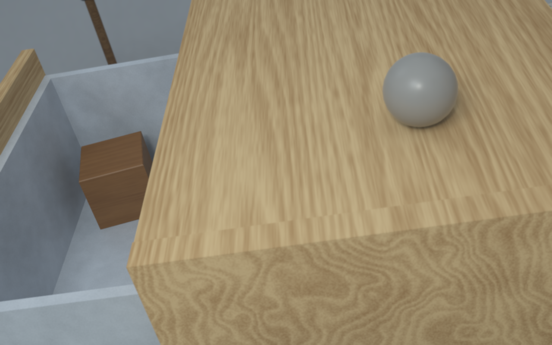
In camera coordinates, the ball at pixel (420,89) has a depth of 0.334 meters.
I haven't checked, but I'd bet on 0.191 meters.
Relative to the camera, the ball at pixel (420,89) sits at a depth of 0.334 meters.
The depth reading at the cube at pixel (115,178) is 0.573 meters.
